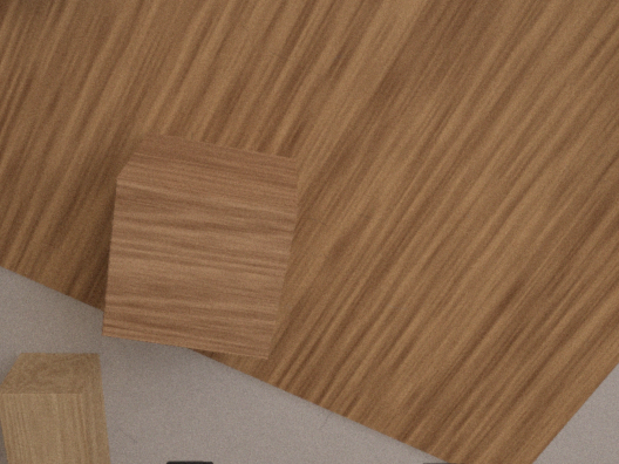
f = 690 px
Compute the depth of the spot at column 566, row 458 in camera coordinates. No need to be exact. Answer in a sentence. The scene depth at the spot at column 566, row 458 is 34 centimetres.
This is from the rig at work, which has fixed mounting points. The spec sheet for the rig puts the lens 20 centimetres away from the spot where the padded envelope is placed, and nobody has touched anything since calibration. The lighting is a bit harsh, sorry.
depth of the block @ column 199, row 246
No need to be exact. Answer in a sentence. The range from the camera to the block @ column 199, row 246 is 22 centimetres.
